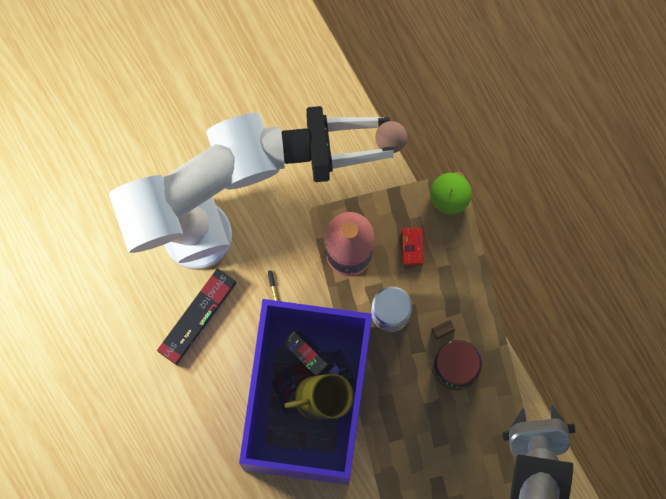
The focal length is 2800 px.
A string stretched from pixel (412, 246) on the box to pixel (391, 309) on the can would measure 0.16 m.
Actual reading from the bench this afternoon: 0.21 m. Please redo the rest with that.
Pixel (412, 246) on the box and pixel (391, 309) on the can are 0.21 m apart.
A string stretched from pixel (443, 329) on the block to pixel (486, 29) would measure 1.34 m.
